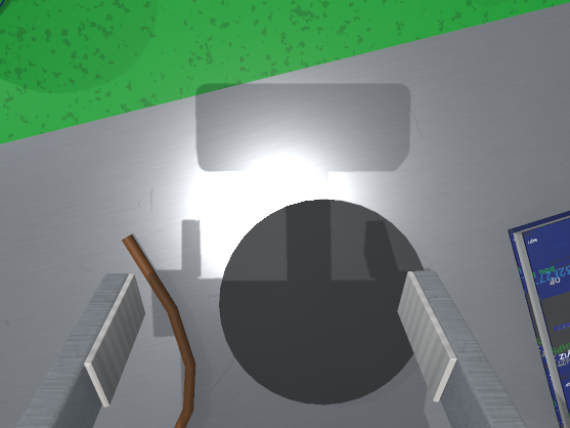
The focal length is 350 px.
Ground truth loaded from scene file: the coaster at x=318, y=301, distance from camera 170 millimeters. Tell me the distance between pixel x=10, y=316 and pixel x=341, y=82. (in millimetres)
about 196 millimeters
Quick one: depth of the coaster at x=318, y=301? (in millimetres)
170 millimeters
